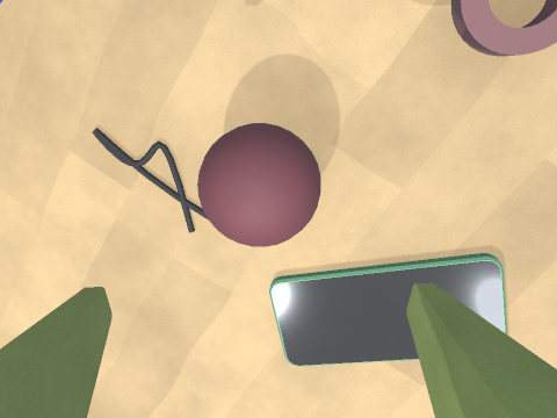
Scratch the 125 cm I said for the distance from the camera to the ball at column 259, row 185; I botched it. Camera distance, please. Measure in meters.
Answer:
0.191 metres
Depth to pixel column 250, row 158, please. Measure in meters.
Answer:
0.193 metres
